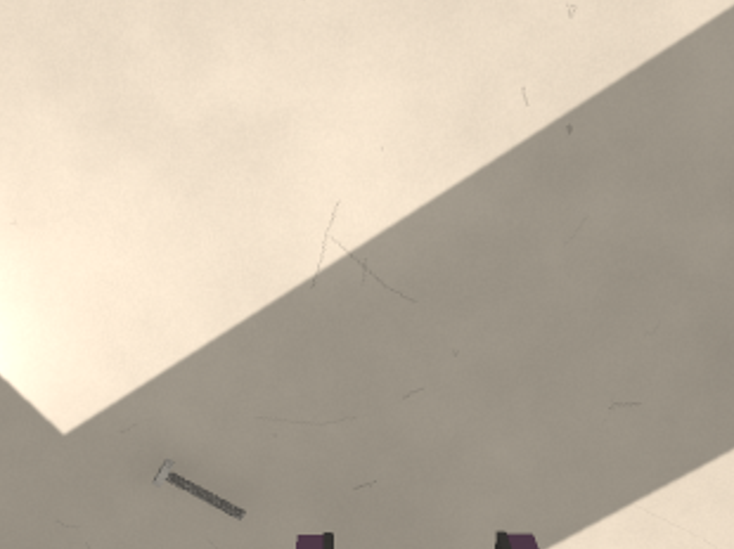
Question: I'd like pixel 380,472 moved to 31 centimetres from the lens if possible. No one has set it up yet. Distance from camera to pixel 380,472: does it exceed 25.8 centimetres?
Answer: no

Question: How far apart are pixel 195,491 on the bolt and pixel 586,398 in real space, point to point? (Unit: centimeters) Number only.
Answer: 10

